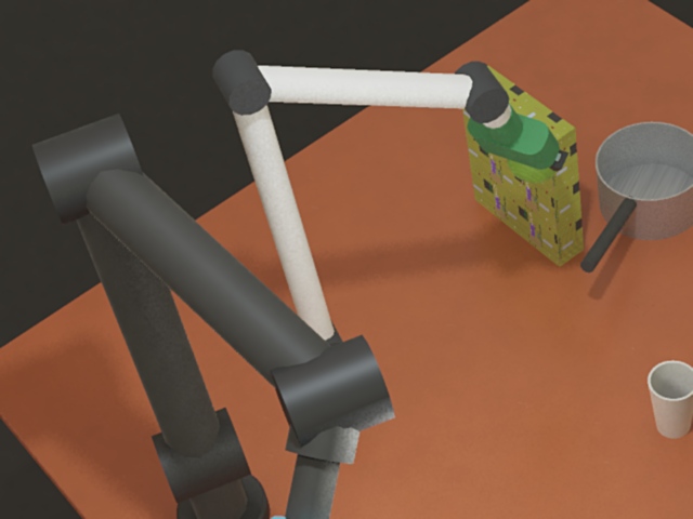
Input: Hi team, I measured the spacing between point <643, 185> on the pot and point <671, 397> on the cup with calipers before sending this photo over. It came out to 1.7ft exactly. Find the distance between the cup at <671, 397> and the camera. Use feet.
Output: 9.1ft
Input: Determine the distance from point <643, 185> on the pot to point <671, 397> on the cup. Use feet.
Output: 1.7ft
